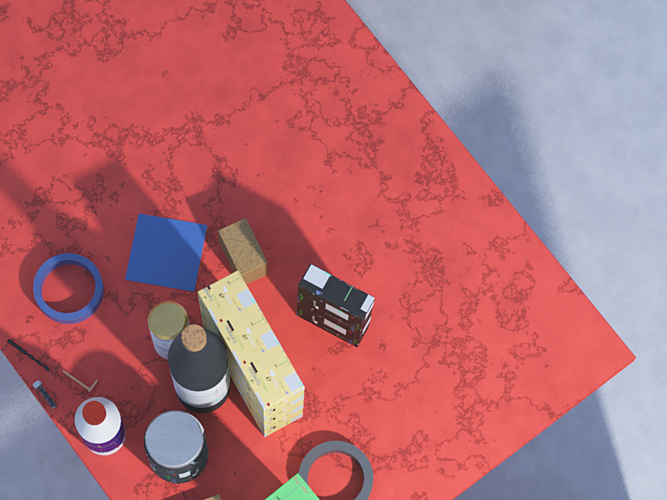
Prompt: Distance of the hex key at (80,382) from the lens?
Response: 261 cm

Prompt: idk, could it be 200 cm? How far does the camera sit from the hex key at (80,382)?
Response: 261 cm

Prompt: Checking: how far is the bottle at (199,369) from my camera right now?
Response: 241 cm

